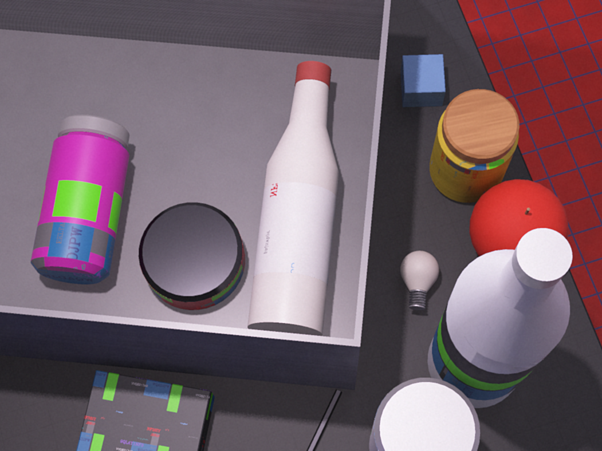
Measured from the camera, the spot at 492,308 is 65 cm away.
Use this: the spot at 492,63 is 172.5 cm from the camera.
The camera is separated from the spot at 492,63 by 172.5 cm.
